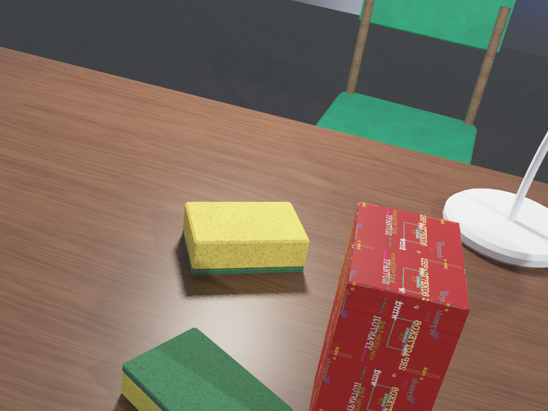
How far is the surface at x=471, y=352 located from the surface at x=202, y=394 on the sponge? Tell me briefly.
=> I get 0.254 meters.
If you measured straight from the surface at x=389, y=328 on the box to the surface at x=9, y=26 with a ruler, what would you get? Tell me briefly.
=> Just about 3.672 meters.
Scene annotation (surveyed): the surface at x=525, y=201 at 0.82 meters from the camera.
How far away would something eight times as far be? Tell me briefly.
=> Going by the figure you gave, it's 6.56 meters.
